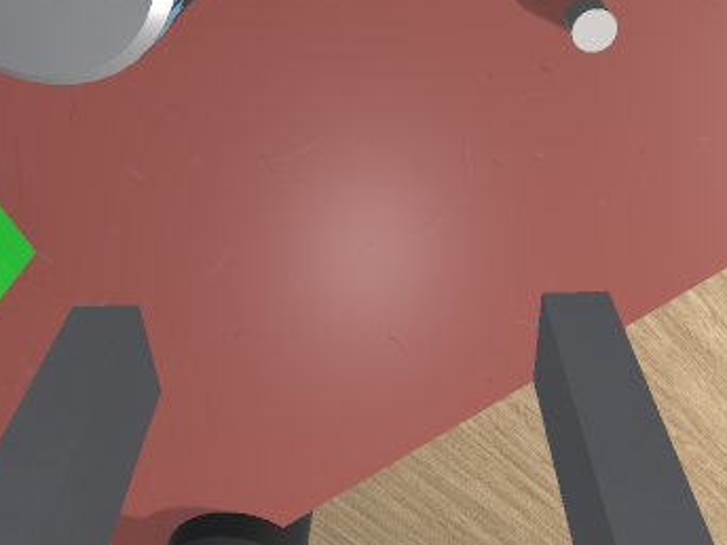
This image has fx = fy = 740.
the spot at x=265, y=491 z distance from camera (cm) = 47.1
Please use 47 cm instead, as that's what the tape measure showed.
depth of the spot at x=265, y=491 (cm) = 47
